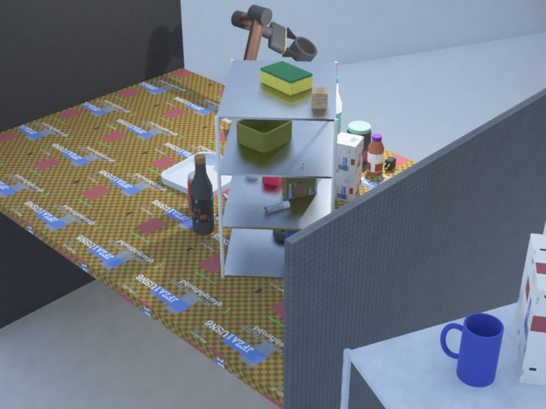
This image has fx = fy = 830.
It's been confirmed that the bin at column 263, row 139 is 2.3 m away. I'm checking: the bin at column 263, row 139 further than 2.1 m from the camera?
Yes.
